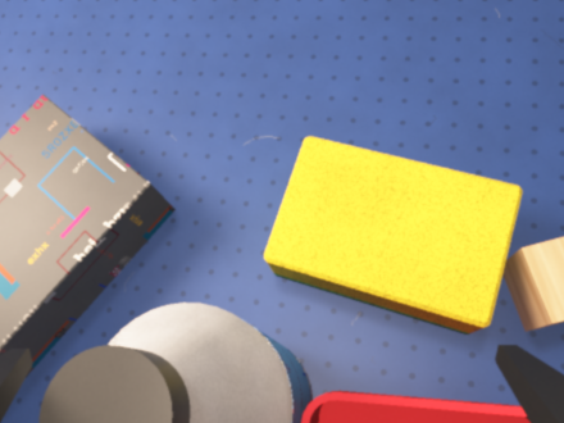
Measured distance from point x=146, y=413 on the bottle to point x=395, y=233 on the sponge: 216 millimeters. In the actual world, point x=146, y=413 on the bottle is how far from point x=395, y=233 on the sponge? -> 216 millimeters.
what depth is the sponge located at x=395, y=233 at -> ~314 millimeters.
